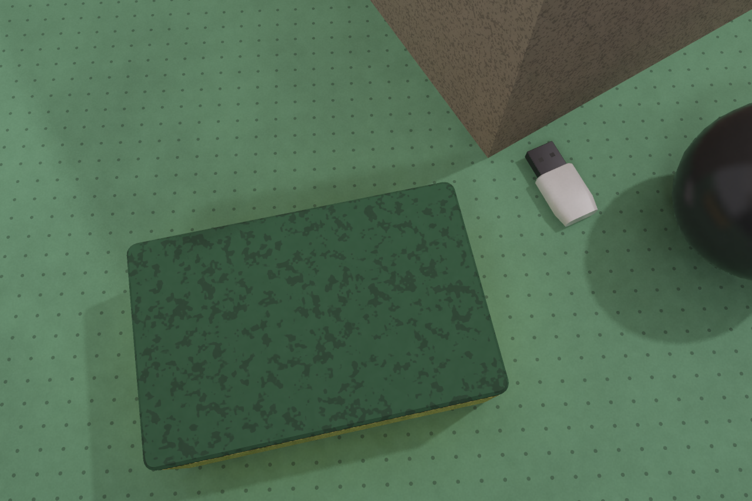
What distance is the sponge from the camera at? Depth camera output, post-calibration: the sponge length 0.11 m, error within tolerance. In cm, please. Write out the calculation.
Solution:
True size ≈ 11.0 cm (as stated)
Endpoints: (135, 361), (483, 291)
Size in the image = √((483 - 135)² + (361 - 291)²) = 355 px
Focal length ≈ 600 px
Depth = focal length · true size / size in the image = 600 · 11.0 / 355 = 18.6 cm
